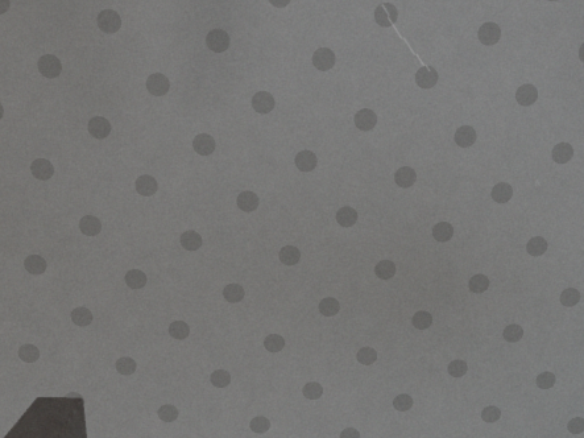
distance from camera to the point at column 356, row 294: 14.7 cm
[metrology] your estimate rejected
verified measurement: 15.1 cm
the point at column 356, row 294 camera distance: 15.1 cm
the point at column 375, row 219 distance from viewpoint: 14.6 cm
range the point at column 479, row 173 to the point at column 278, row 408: 6.2 cm
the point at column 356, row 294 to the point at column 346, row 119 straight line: 3.5 cm
